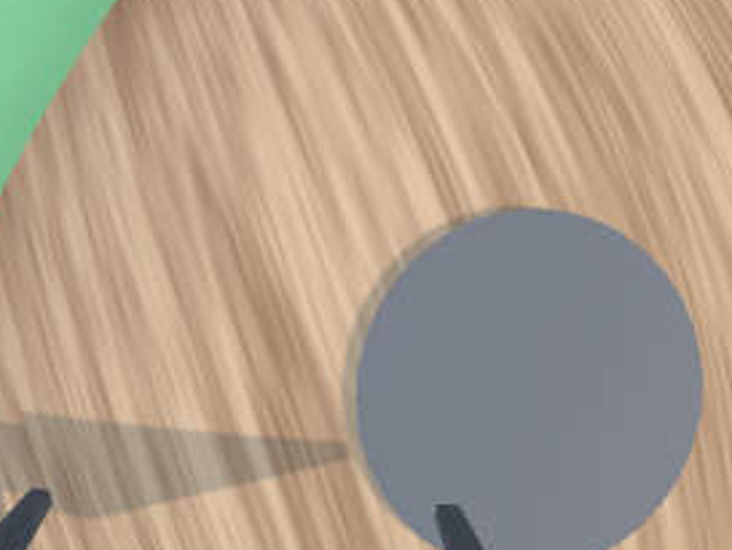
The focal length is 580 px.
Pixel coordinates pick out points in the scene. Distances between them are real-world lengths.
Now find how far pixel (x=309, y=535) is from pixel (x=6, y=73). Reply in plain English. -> I get 15.6 cm.
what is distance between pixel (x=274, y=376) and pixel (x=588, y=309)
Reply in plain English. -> About 8.3 cm apart.
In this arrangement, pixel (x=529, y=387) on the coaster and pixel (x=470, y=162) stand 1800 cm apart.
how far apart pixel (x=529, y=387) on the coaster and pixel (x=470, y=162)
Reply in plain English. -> That 1800 cm doesn't fit this picture. I'd estimate 6 cm.
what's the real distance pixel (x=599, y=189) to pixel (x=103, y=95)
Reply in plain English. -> I get 14.5 cm.
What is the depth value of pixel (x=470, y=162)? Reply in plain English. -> Close to 15 cm.
